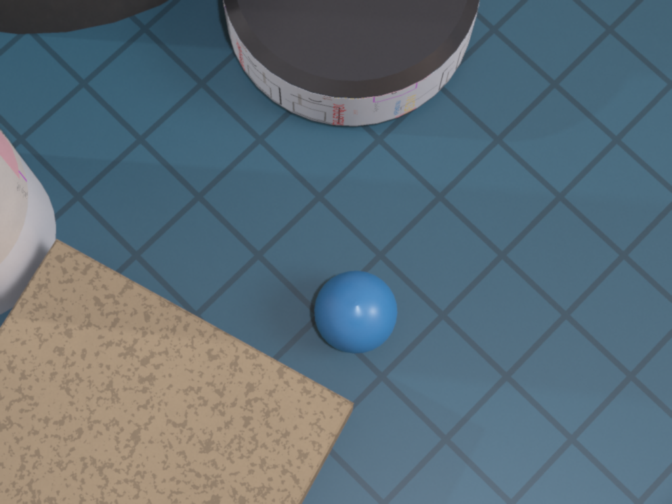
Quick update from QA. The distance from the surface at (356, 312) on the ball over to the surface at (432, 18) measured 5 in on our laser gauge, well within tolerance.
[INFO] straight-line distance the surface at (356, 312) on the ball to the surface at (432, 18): 5 in.
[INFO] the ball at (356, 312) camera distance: 19.4 in.
